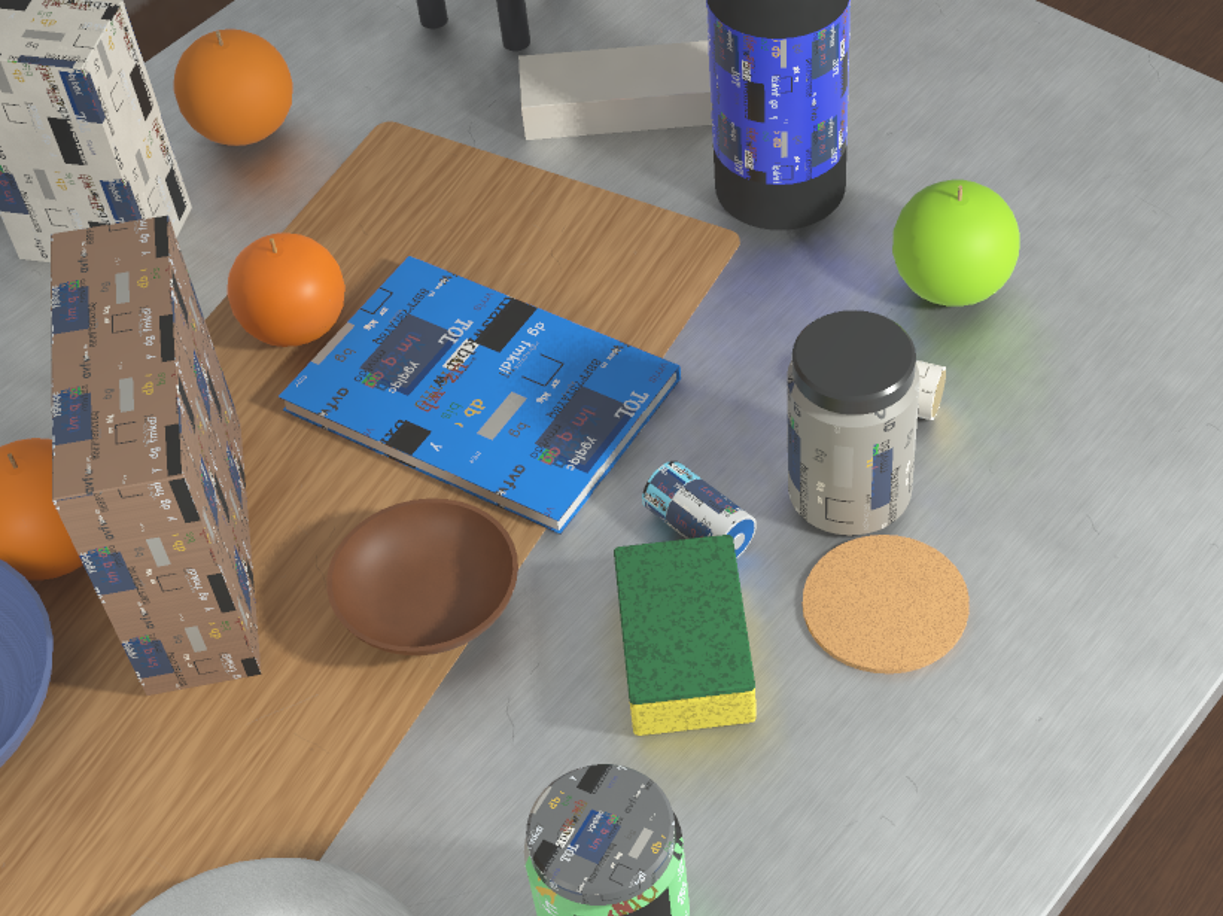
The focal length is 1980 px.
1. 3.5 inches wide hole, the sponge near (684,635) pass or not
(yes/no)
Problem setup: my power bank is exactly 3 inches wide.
yes
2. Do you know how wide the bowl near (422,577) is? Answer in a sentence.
The span of the bowl near (422,577) from edge to edge is 4.1 inches.
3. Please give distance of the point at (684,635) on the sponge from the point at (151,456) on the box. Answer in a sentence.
Taking depth into account, the point at (684,635) on the sponge and the point at (151,456) on the box are 11.4 inches apart.
